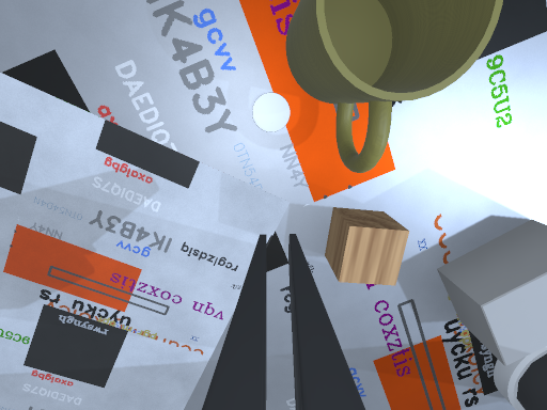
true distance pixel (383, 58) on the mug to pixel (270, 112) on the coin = 3.2 inches
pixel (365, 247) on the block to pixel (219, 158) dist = 4.5 inches
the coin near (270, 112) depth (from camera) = 8.2 inches
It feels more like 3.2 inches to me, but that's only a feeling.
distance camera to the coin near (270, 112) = 8.2 inches
